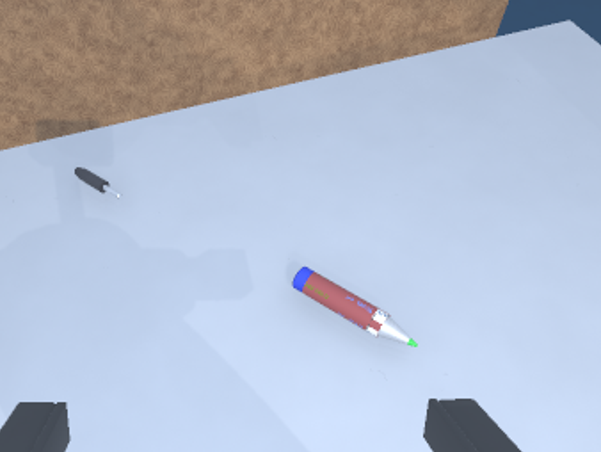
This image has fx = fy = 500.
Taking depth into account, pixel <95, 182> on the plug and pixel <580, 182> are 36.6 cm apart.
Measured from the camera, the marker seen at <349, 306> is 31.4 cm away.
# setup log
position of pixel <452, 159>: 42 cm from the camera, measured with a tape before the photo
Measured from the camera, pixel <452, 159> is 42 cm away.
